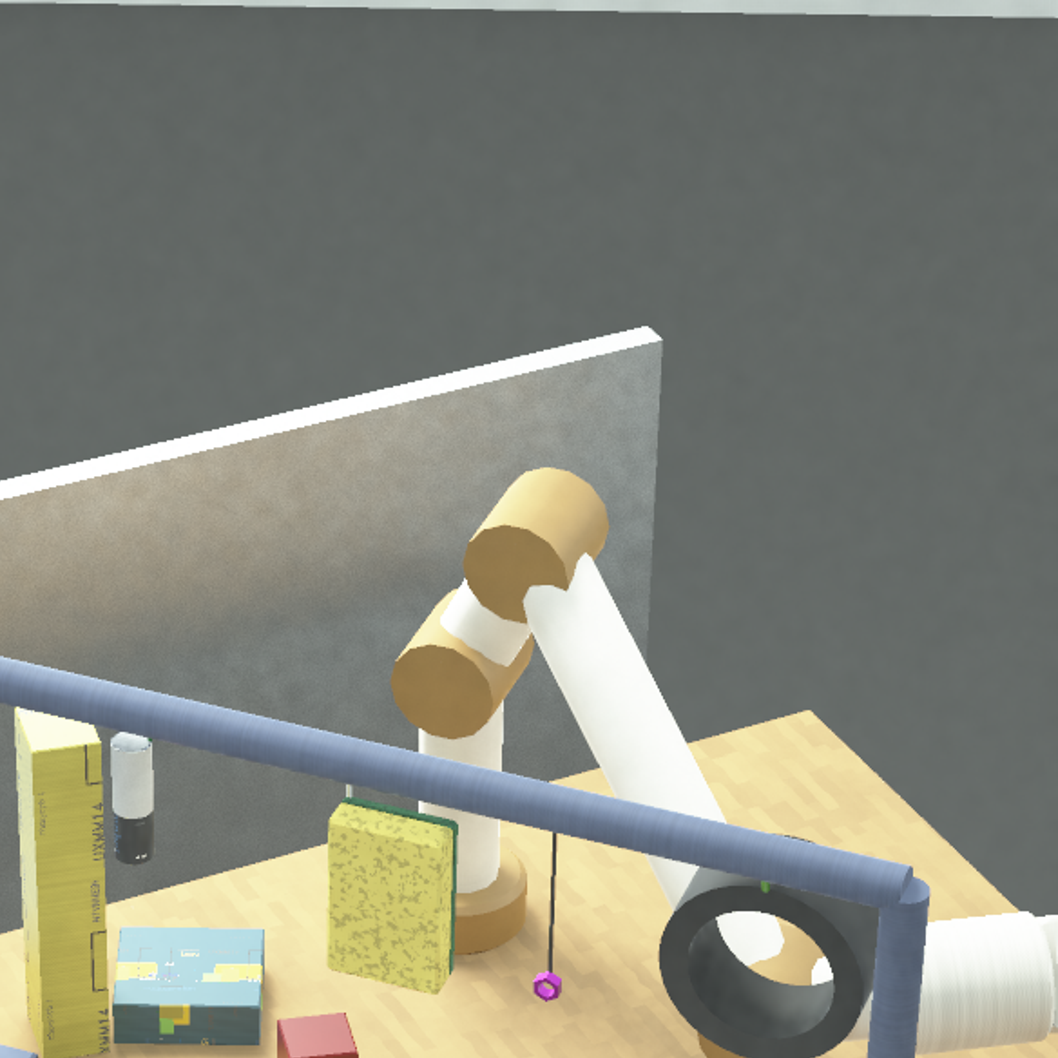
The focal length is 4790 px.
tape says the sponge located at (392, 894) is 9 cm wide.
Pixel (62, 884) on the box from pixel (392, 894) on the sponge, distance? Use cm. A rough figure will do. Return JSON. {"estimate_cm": 41}
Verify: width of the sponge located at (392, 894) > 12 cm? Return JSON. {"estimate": false}
